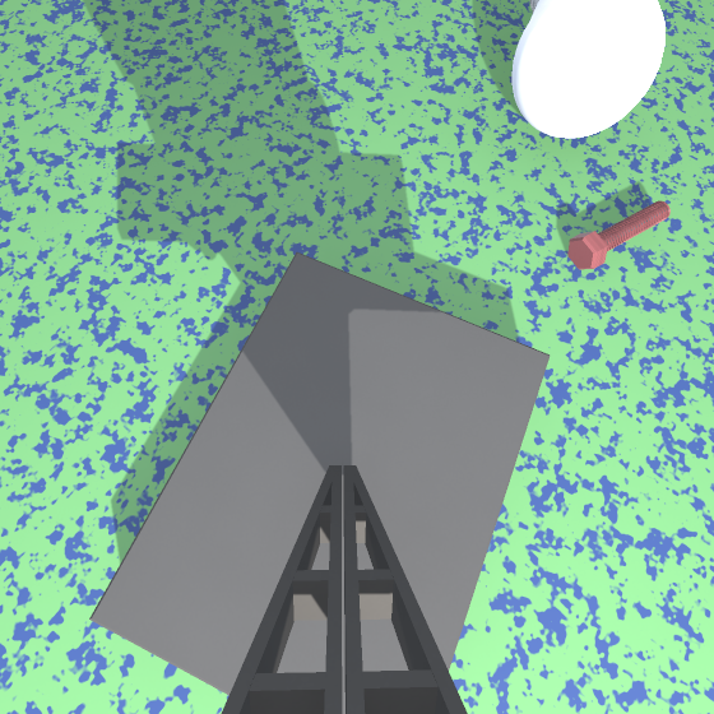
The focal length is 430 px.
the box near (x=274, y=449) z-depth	12.4 cm
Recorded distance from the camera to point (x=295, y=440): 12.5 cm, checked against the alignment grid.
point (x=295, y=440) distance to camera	12.5 cm
